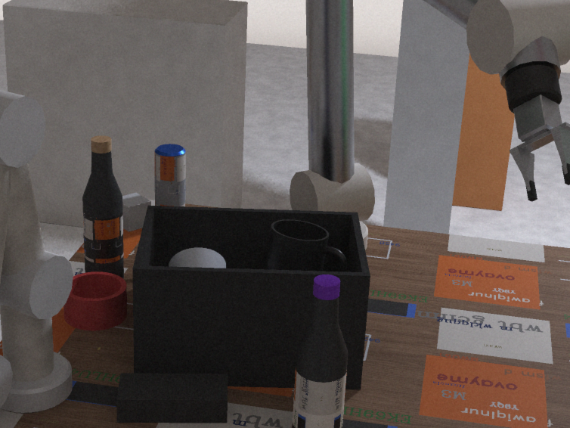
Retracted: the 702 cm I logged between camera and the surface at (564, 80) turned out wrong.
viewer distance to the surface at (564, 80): 568 cm
